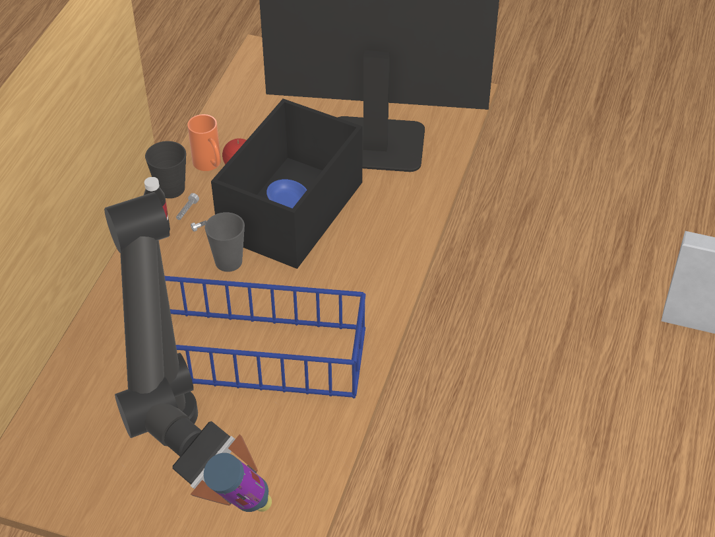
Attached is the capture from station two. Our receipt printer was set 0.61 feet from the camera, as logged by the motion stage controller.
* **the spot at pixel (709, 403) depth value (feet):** 11.4
